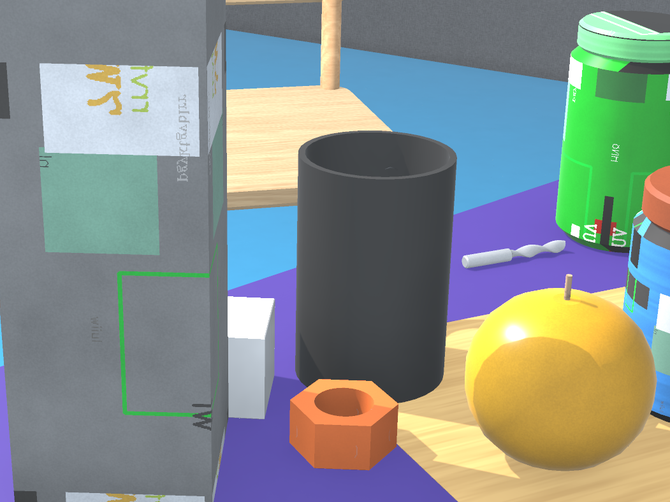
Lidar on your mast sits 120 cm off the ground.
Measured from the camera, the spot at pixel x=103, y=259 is 46.5 cm away.
